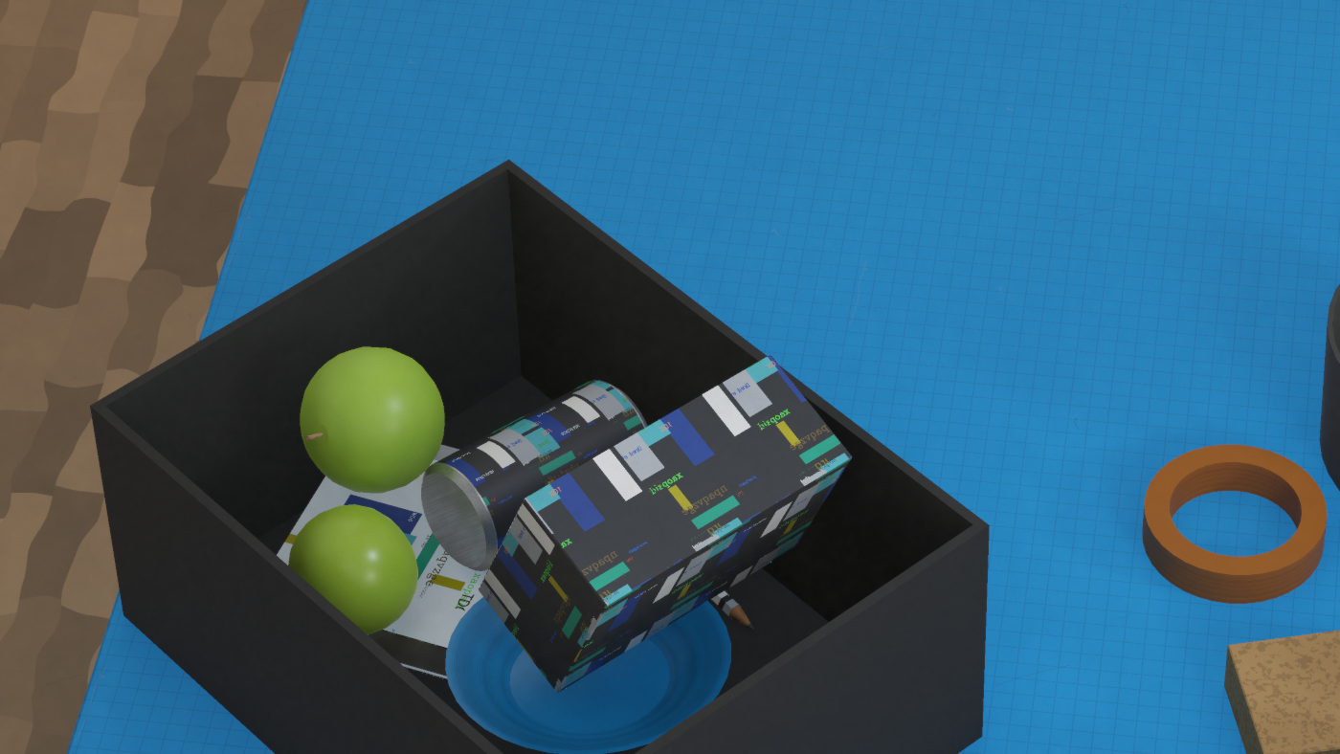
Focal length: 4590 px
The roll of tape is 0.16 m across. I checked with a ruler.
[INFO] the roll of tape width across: 0.16 m.
